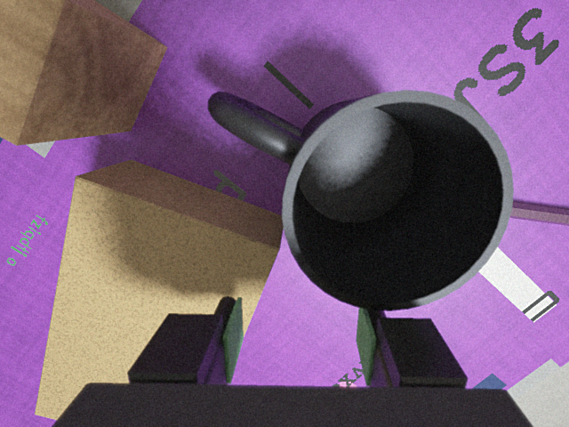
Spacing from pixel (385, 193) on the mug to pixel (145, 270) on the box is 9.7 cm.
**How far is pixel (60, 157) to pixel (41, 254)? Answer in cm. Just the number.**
4.9

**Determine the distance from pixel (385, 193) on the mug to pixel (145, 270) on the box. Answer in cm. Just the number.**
9.7

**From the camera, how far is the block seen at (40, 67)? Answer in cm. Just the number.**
7.4

